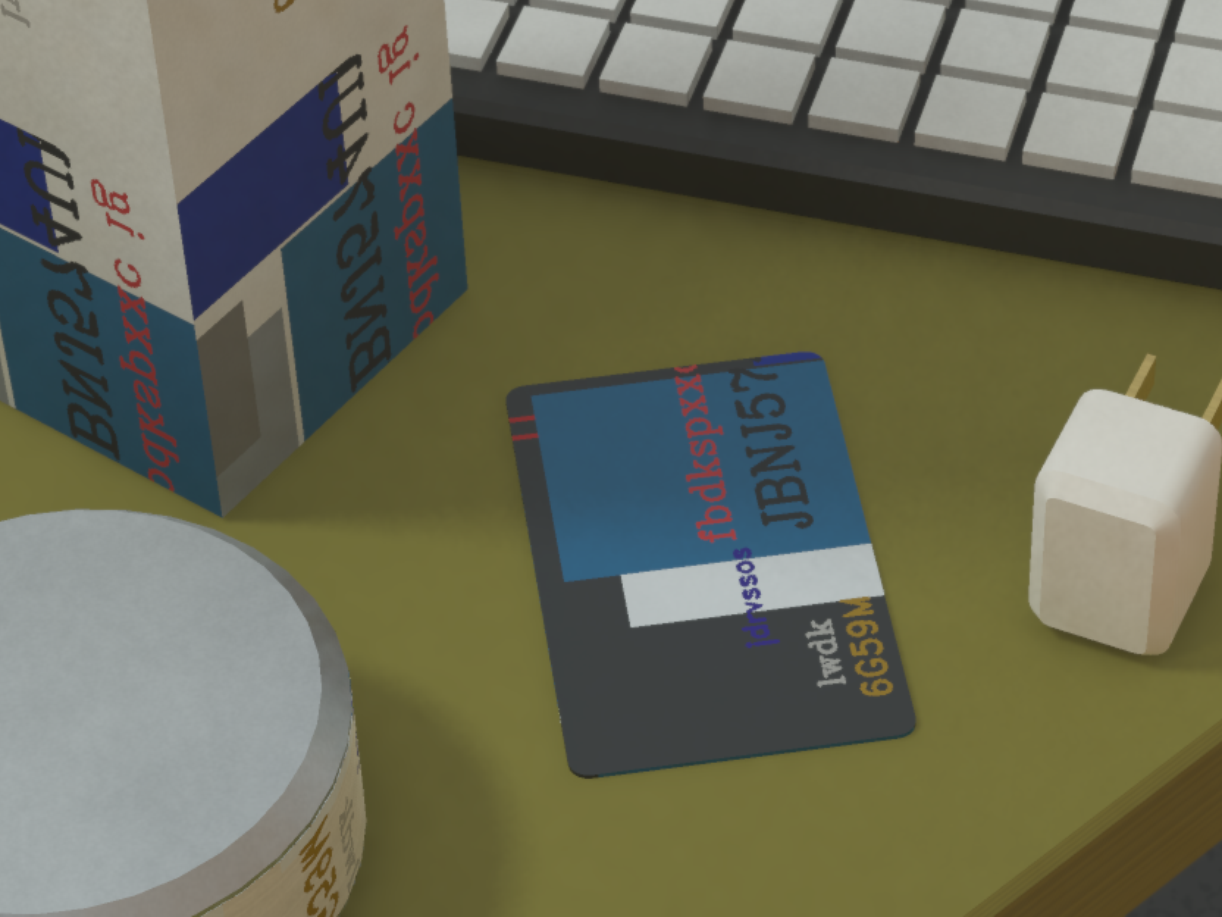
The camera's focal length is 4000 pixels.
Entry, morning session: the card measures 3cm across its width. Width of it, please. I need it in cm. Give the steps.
Actual span ≈ 3.0 cm (as stated)
So the width is 3.0 cm.
